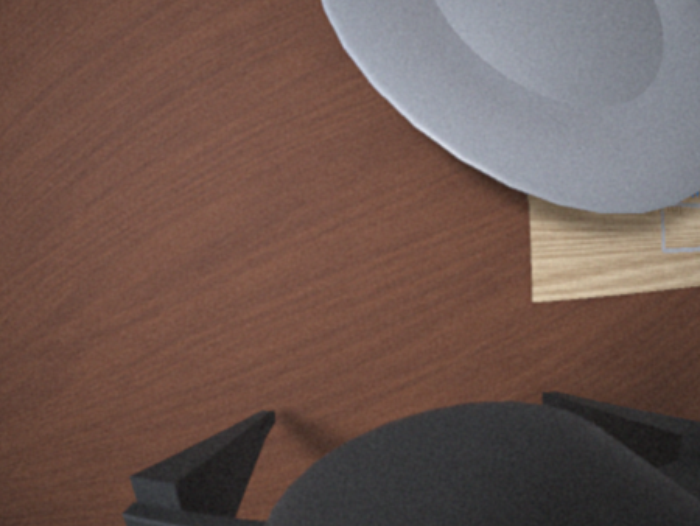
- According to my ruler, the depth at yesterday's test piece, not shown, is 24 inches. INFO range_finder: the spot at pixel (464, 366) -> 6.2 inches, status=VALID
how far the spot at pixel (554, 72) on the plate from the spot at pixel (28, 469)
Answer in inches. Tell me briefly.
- Straight line: 15.5 inches.
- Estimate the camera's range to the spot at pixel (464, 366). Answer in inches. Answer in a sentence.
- It's 6.2 inches away.
